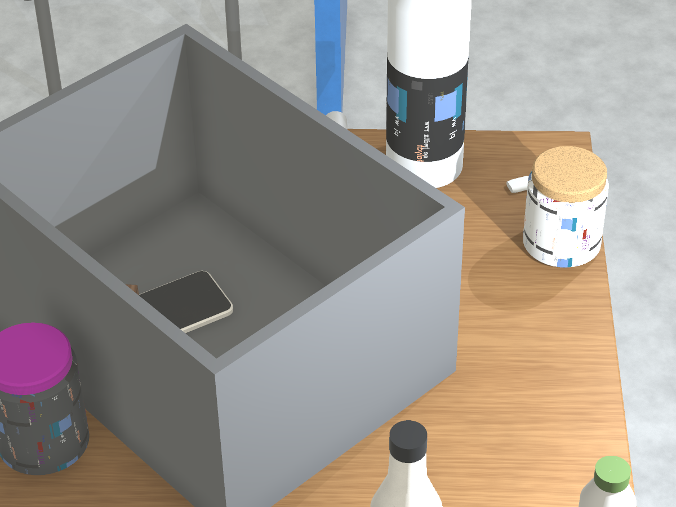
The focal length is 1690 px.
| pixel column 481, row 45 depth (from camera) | 3.6 meters |
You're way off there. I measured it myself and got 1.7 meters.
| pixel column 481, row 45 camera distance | 1.7 meters |
